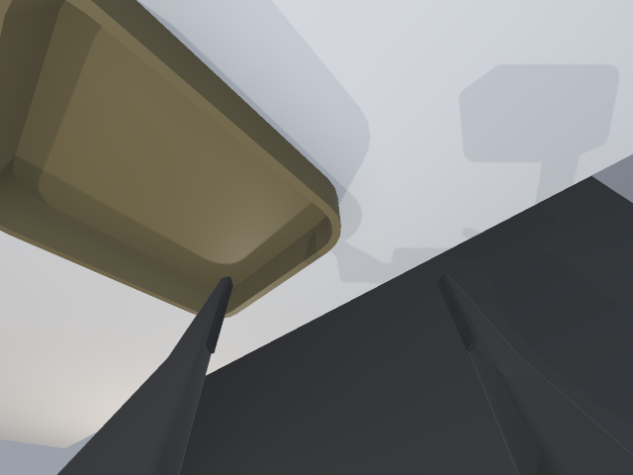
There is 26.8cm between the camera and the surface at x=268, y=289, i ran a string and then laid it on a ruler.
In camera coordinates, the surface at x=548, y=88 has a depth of 18.6cm.
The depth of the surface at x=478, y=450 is 48.5cm.
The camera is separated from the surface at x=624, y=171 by 131.3cm.
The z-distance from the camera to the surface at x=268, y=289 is 26.8cm.
